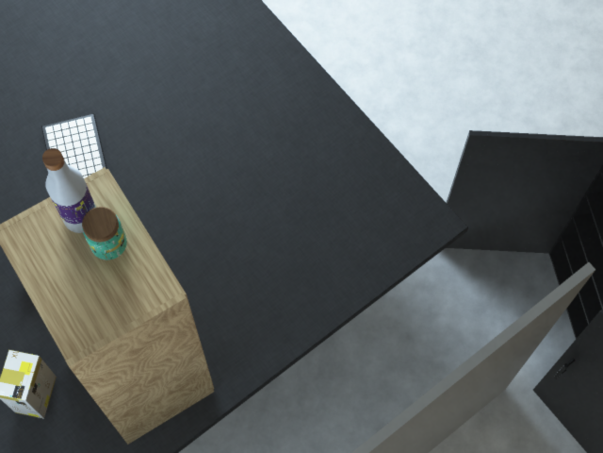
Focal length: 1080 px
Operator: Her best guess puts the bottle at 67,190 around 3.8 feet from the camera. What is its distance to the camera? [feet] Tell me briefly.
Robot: Seen from the camera, the bottle at 67,190 lies at a depth of 5.5 feet.
